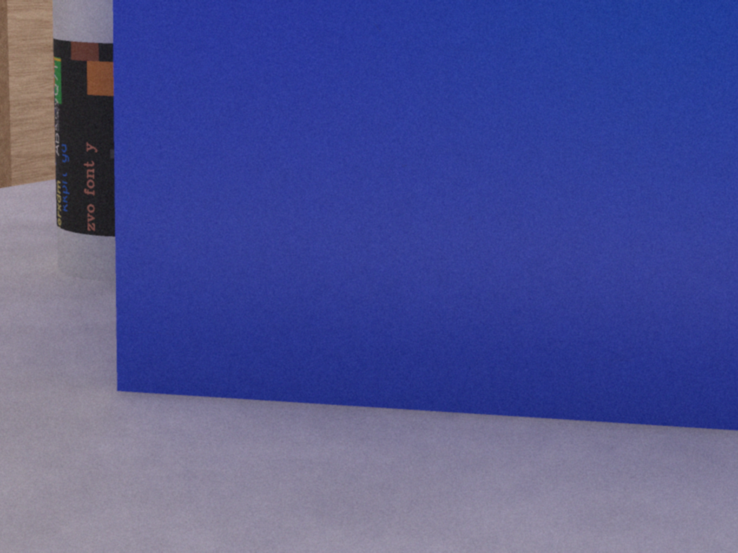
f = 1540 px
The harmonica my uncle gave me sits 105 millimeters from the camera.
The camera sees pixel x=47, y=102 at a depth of 2564 millimeters.
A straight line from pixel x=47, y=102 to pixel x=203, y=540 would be 2353 millimeters long.
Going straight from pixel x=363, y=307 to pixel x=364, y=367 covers 15 millimeters.
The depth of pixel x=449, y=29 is 353 millimeters.
